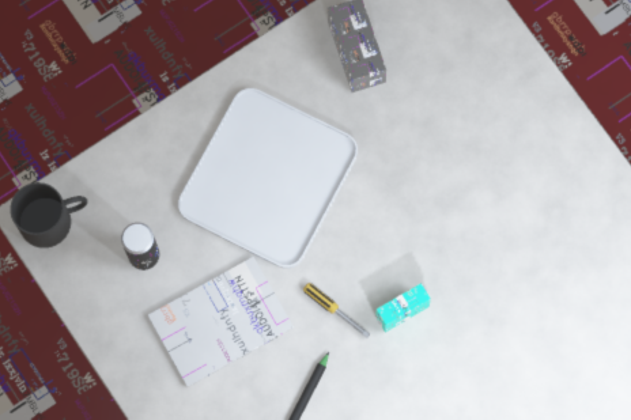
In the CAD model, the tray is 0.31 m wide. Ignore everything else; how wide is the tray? 0.31 m.
